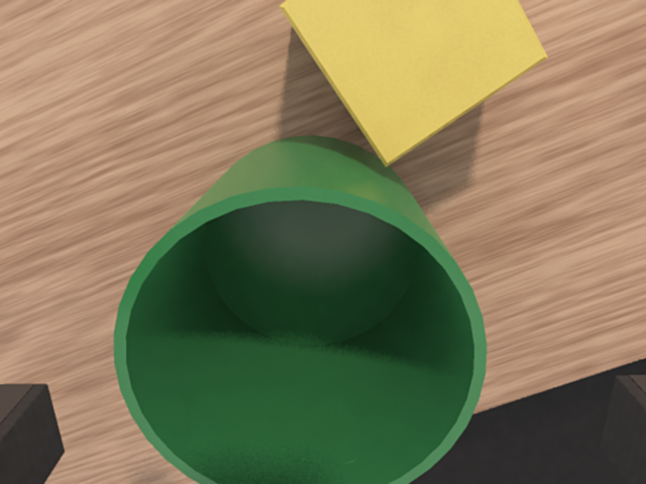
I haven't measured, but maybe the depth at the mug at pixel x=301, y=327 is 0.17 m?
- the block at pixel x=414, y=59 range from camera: 0.13 m
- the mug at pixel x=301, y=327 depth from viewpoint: 0.21 m
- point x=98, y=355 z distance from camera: 0.22 m
